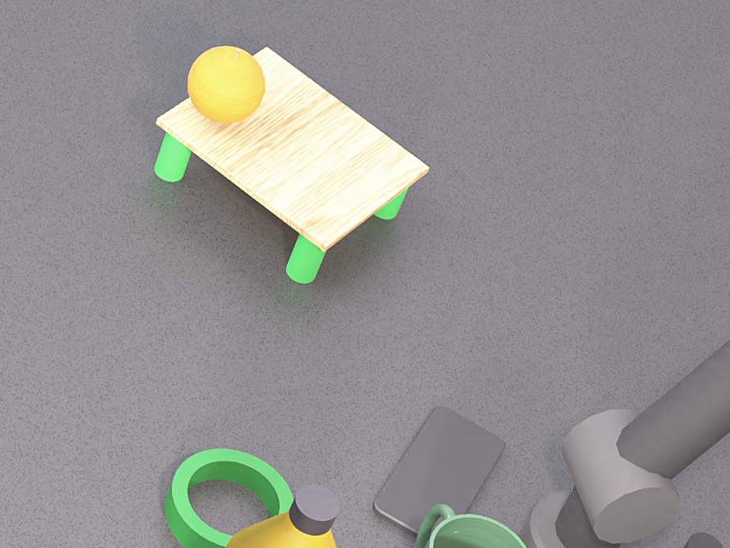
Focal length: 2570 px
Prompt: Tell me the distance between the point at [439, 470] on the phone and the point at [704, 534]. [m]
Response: 0.26

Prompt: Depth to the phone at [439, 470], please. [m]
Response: 2.14

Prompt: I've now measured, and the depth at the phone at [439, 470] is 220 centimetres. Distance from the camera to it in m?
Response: 2.2

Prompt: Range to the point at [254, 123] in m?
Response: 2.35

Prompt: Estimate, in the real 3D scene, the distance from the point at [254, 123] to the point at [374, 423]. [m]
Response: 0.32

